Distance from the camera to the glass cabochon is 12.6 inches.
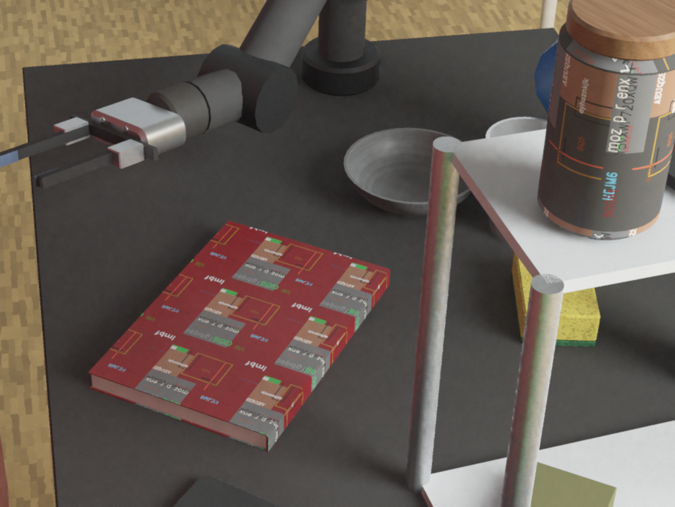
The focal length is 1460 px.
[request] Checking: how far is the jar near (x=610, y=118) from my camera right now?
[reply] About 32.6 inches.
